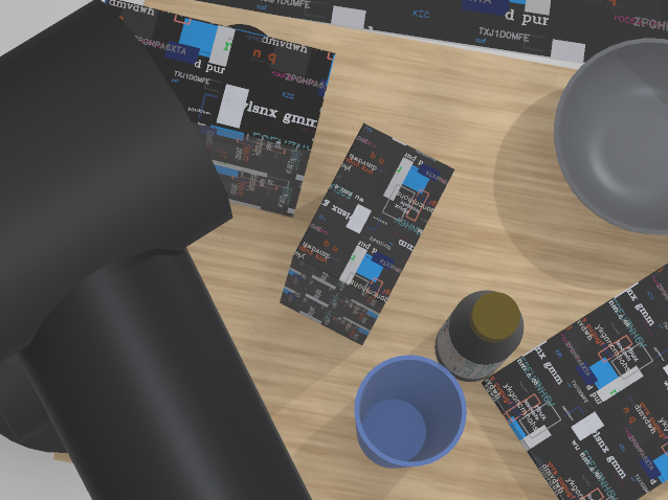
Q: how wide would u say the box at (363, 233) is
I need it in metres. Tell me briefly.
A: 0.06m or so.
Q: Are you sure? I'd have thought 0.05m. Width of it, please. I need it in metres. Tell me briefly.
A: I'd put it at 0.06m.
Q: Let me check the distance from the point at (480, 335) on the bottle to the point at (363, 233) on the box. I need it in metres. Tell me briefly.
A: It's about 0.1m.
